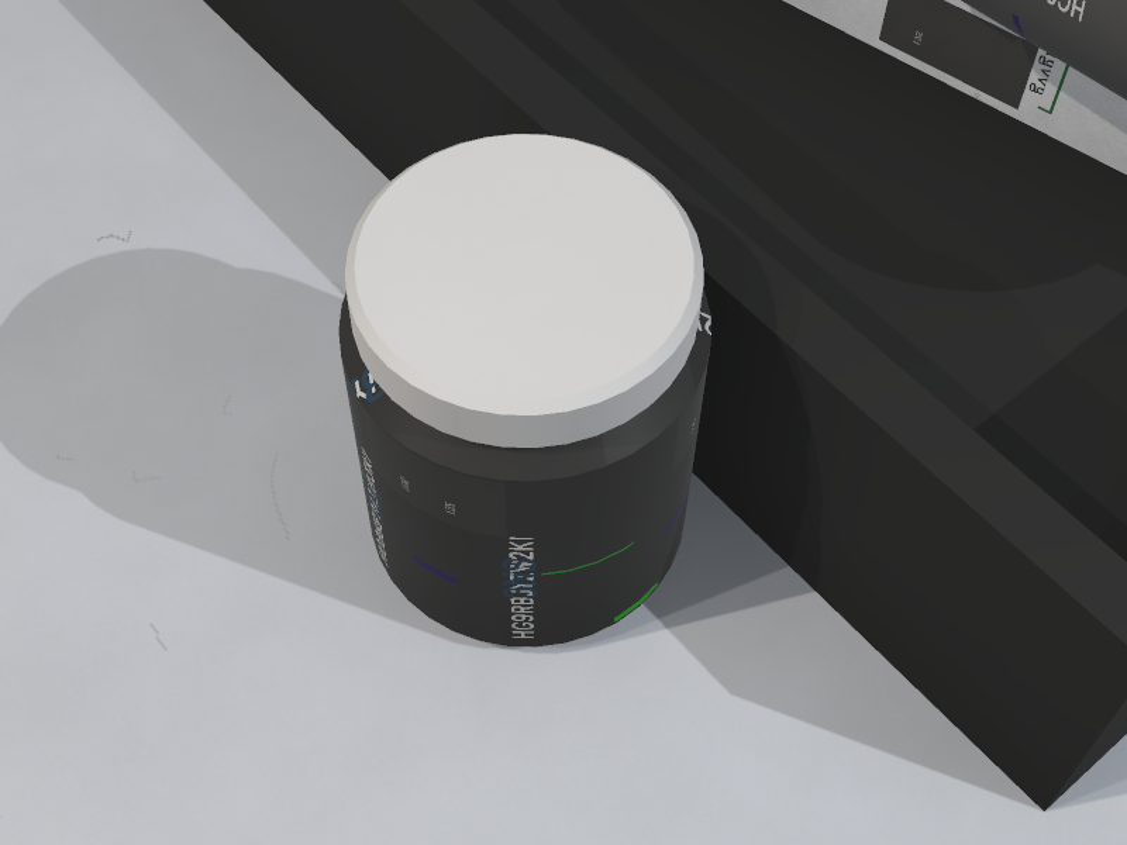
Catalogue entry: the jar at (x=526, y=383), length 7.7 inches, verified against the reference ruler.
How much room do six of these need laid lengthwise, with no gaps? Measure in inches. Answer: Going by the figure you gave, it's 46.2 inches.
